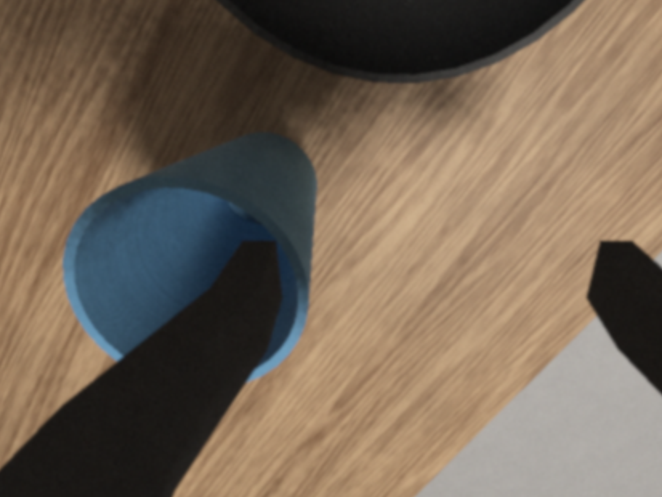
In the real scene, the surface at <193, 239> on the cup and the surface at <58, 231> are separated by 9.5 centimeters, point to point.
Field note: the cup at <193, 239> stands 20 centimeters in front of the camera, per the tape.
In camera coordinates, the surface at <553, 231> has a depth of 22.7 centimeters.
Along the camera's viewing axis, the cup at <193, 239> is 20 centimeters out.
